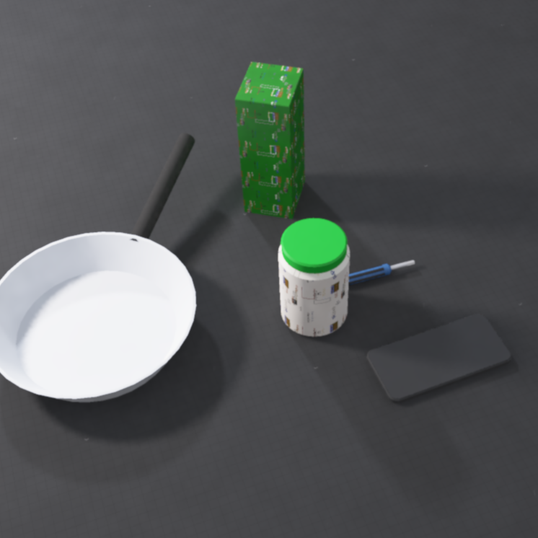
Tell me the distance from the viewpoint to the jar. 946 mm
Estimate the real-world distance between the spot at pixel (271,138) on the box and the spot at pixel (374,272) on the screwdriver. 205 mm
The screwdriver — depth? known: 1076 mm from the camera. 1076 mm
